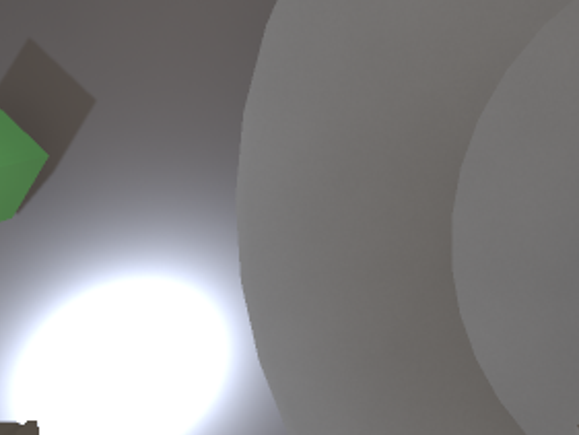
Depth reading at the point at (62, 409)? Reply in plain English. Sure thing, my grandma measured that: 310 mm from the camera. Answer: The camera is separated from the point at (62, 409) by 310 mm.
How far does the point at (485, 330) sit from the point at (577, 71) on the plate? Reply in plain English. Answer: A string stretched from the point at (577, 71) on the plate to the point at (485, 330) would measure 67 mm.
